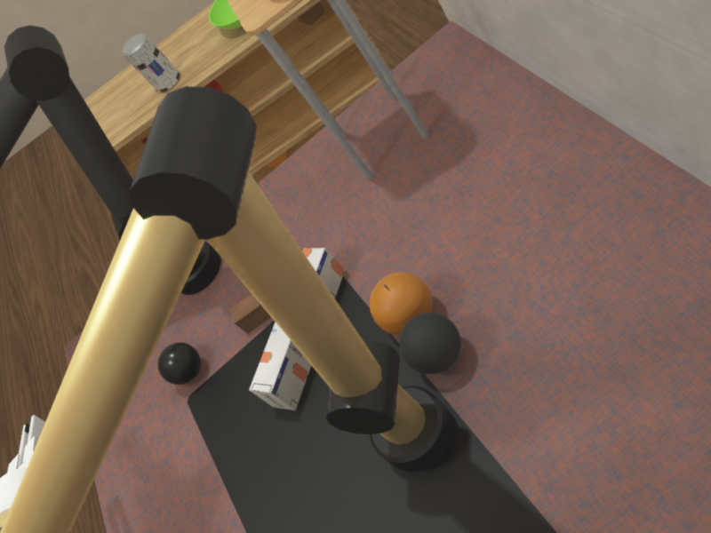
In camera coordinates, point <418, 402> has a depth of 30.4 inches.
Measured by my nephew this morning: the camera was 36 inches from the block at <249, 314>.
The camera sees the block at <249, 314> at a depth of 36 inches.
